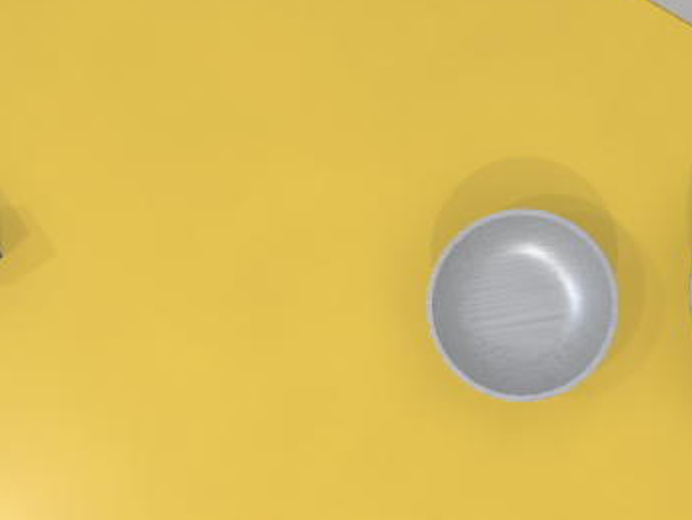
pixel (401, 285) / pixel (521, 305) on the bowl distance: 0.062 m.
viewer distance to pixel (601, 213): 0.474 m.
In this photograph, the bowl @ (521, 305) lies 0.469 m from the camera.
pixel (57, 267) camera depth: 0.489 m.
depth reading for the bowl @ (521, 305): 0.469 m.
